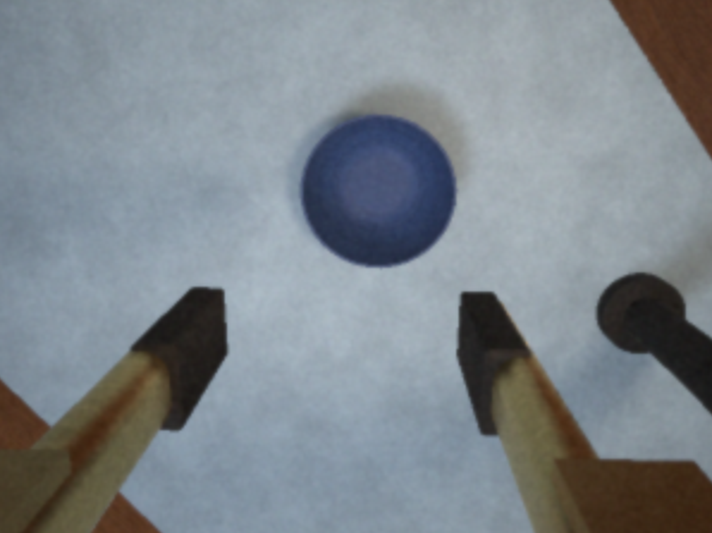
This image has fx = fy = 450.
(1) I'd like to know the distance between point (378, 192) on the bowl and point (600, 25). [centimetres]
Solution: 27.9 cm
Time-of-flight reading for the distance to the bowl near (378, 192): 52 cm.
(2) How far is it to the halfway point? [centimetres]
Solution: 26 cm
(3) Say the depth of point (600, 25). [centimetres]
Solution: 44.5 cm
